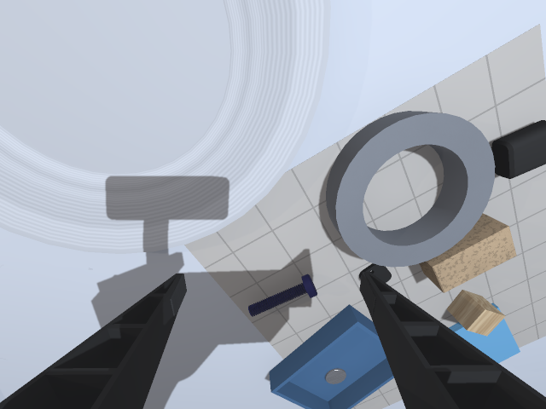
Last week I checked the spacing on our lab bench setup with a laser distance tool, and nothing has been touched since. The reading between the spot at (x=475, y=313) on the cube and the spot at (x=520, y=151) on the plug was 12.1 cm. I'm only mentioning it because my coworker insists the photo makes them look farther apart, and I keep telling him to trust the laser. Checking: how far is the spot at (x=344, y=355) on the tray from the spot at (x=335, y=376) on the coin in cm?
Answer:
2.4
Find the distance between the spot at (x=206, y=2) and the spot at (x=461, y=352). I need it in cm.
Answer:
16.8
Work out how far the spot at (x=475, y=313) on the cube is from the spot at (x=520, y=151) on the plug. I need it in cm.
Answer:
12.1
